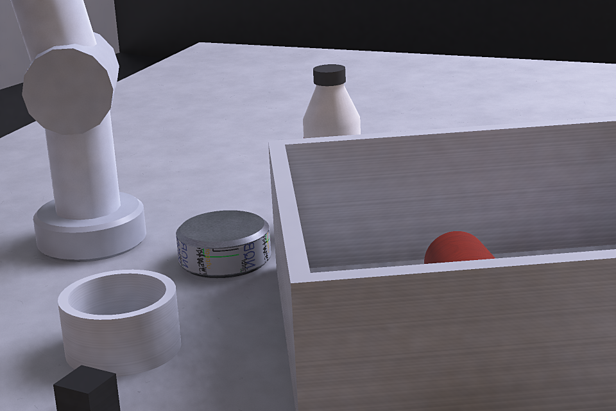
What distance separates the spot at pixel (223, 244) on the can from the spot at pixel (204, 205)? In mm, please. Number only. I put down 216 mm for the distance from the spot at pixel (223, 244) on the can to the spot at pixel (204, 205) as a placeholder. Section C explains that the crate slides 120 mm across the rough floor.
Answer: 193
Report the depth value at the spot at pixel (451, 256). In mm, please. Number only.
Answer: 915
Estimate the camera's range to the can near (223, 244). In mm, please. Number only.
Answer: 1050
